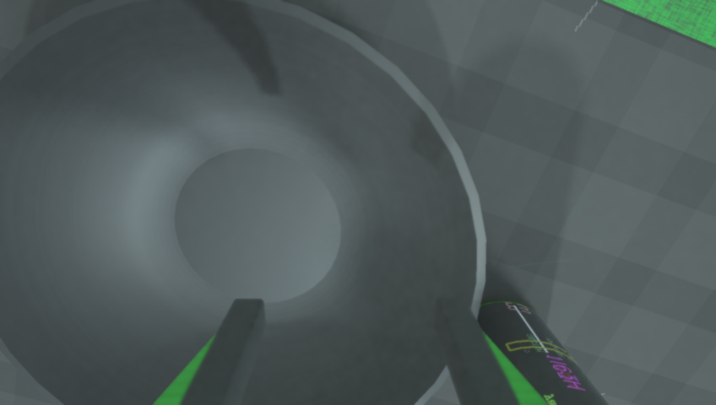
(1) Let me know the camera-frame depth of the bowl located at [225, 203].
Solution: Approximately 168 mm
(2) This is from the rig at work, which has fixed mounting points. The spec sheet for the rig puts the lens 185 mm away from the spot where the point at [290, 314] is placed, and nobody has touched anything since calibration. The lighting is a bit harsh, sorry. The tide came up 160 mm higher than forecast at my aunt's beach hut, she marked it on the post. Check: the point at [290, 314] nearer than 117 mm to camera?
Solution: No
